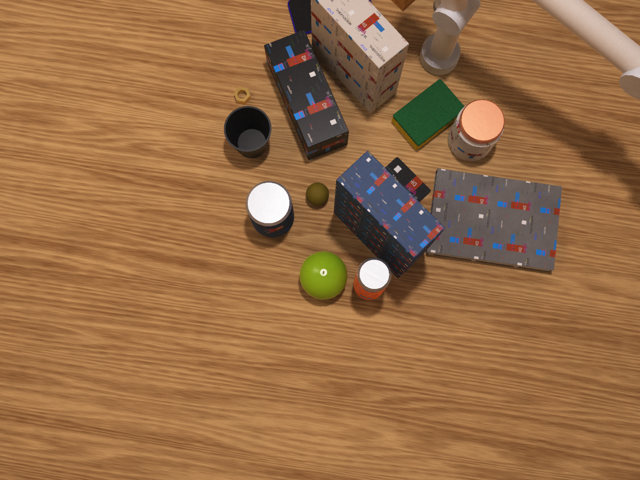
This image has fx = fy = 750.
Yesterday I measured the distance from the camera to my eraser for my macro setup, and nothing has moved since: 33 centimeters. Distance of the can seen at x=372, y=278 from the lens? Approx. 115.1 centimeters
